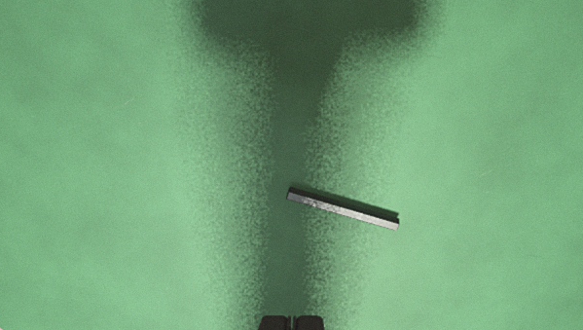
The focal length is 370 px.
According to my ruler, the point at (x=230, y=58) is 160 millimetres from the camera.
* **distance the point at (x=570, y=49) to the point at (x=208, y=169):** 167 millimetres
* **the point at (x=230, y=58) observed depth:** 160 millimetres
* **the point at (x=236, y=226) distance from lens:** 188 millimetres
